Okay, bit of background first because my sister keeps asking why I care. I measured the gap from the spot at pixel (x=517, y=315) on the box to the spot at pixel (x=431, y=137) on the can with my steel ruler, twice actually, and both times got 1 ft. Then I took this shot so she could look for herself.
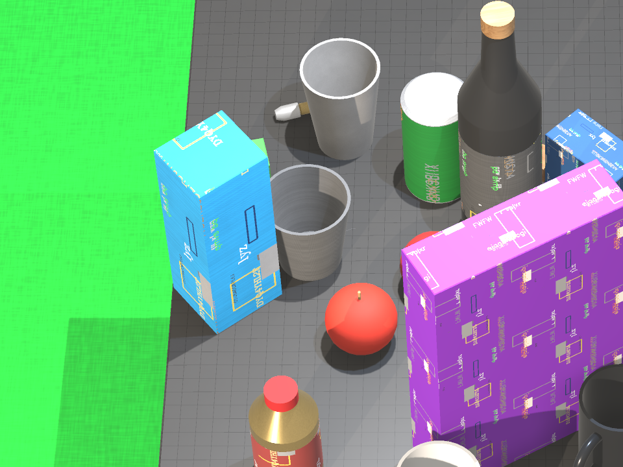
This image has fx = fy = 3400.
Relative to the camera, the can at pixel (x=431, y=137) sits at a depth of 10 ft.
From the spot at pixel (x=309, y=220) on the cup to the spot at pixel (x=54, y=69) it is 4 ft.
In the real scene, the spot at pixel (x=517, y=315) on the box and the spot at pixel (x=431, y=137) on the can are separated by 1 ft, point to point.
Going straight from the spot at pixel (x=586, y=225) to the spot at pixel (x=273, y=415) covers 1 ft.
